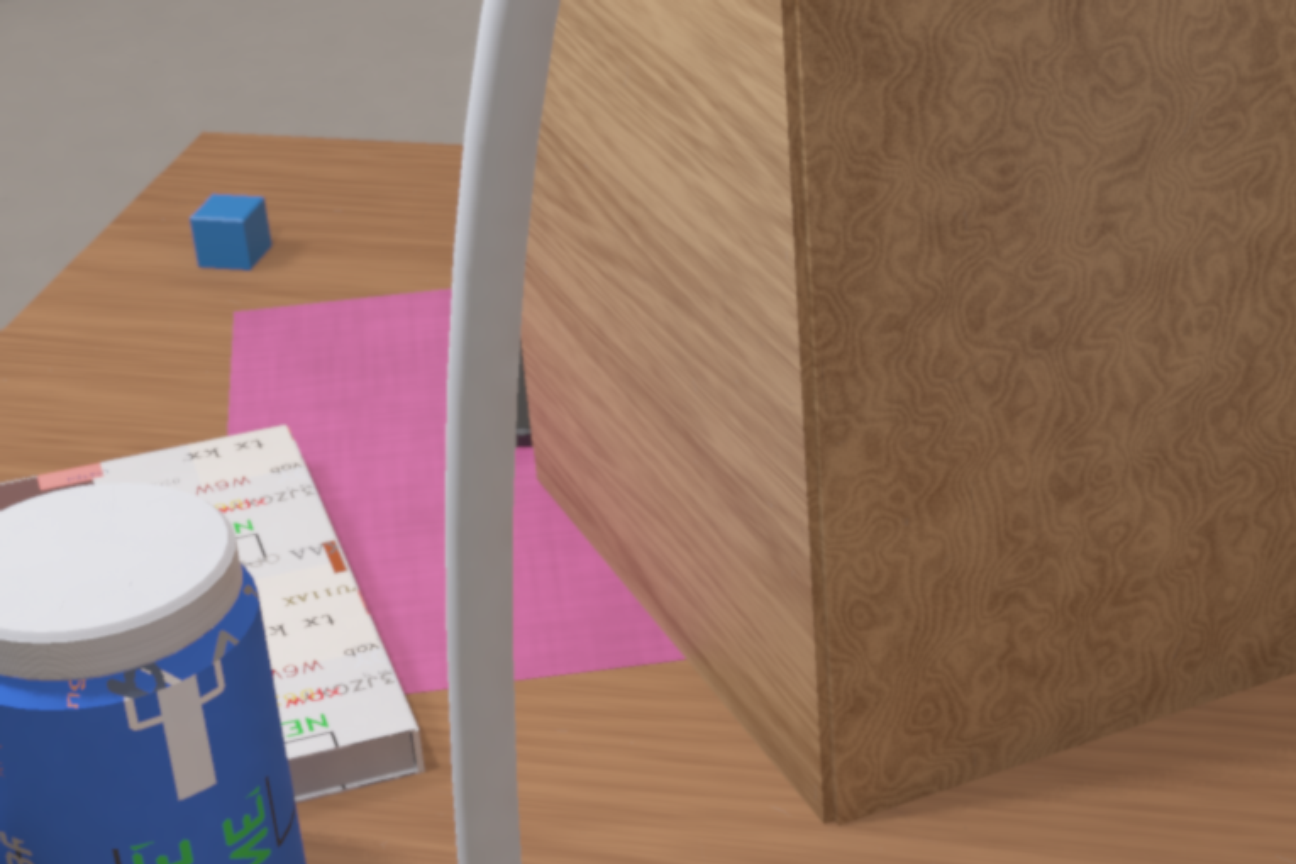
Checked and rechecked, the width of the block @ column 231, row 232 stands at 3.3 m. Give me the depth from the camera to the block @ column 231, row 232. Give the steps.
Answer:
3.3 m can't be right, so I'll go by the picture.
Physical size ≈ 3.3 cm
Opposite edges: (192, 232), (270, 232)
Size in pixels = 270 − 192 = 78 px
Focal length ≈ 2770 px
Depth = focal length × physical size / size in pixels = 2770 × 3.3 / 78 = 117.2 cm
